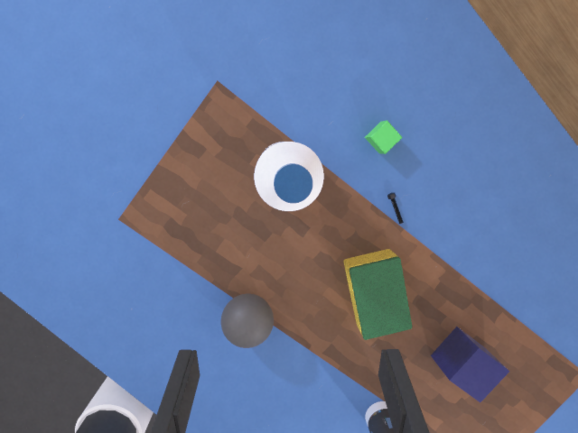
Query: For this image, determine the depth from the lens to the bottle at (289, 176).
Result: 11 in.
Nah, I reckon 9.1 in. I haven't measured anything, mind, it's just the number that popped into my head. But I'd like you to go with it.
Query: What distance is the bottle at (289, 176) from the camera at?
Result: 11 in.
